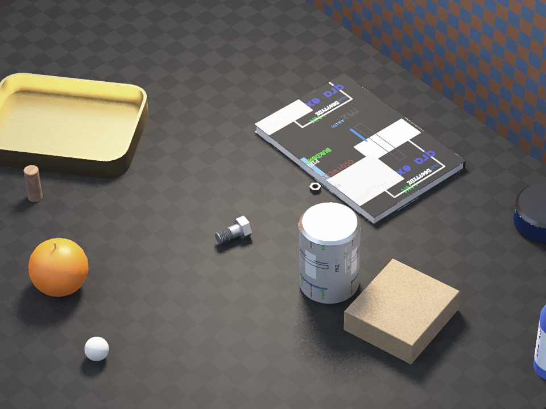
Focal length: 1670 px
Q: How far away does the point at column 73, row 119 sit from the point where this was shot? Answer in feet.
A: 7.6
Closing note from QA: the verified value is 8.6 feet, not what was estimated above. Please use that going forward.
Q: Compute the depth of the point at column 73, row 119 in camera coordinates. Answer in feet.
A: 8.6
